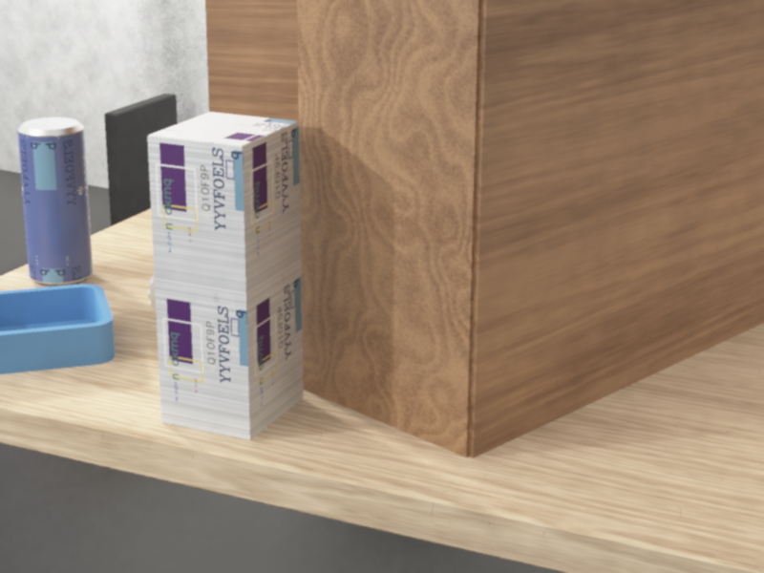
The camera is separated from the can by 1183 millimeters.
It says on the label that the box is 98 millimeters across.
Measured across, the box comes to 98 millimeters.
